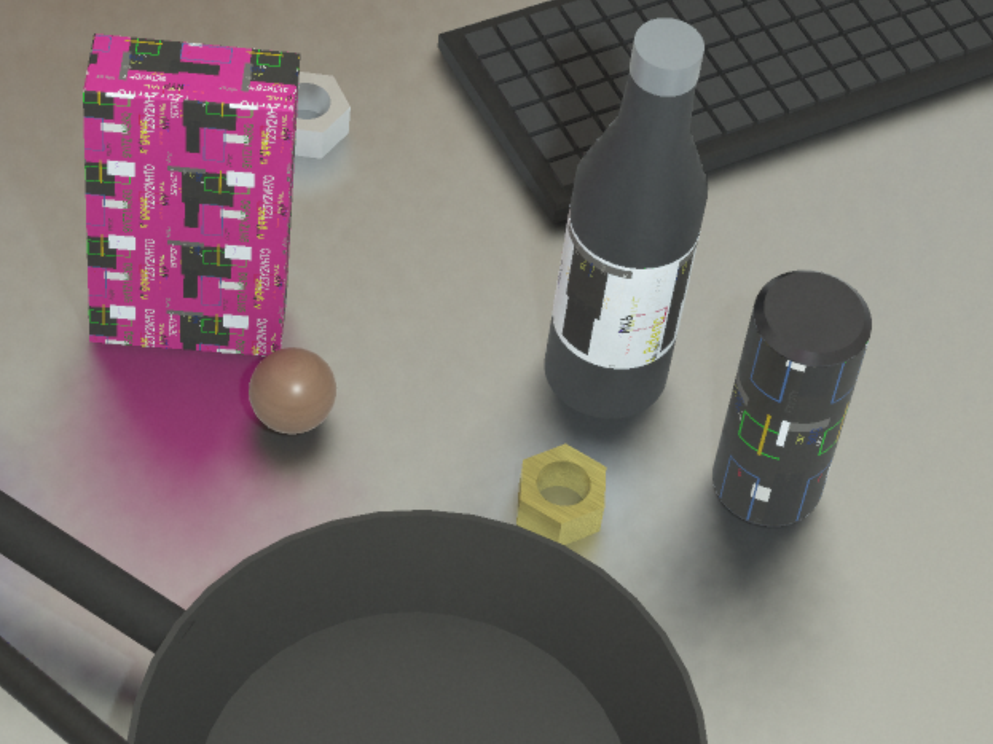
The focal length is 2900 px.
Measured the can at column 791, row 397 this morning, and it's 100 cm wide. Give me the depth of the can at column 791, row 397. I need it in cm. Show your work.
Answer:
100 cm can't be right, so I'll go by the picture.
Physical span: about 5.1 cm
Edges: (735, 381), (845, 414)
Apparent span = sqrt((845 - 735)^2 + (414 - 381)^2) = 115 px
Depth = focal length * physical span / apparent span = 2900 * 5.1 / 115 = 128.6 cm
